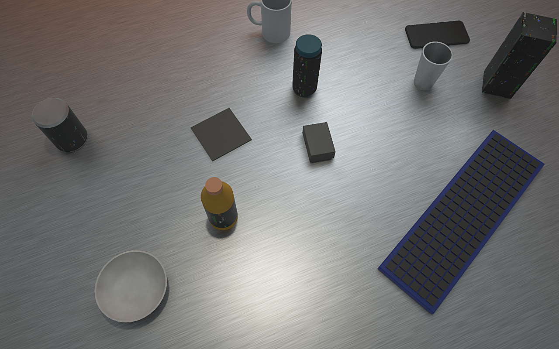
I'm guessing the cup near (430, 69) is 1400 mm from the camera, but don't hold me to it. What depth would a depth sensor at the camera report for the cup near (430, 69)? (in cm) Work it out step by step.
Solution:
Real size ≈ 6.0 cm
Edges: (420, 58), (441, 73)
Size in pixels = √((441 − 420)² + (73 − 58)²) = 26 px
Focal length ≈ 440 px
Depth = focal length × real size / size in pixels = 440 × 6.0 / 26 = 101.5 cm
